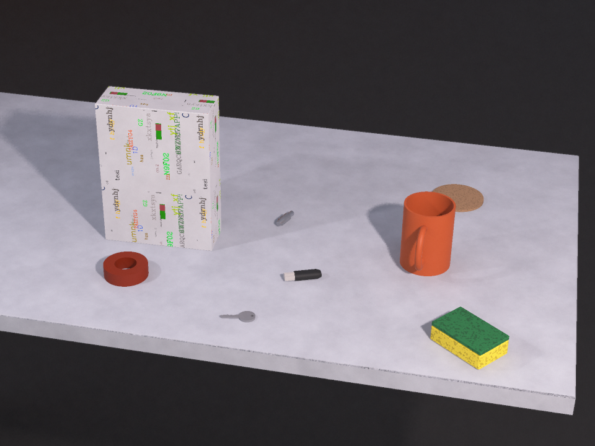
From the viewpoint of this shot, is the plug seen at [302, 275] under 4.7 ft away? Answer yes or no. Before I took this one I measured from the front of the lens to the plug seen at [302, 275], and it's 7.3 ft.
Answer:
No.
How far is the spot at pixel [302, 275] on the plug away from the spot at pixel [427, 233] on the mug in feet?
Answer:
0.8 ft
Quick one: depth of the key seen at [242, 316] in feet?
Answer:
The camera is 7 ft from the key seen at [242, 316].
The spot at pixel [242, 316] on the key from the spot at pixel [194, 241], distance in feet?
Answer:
0.8 ft
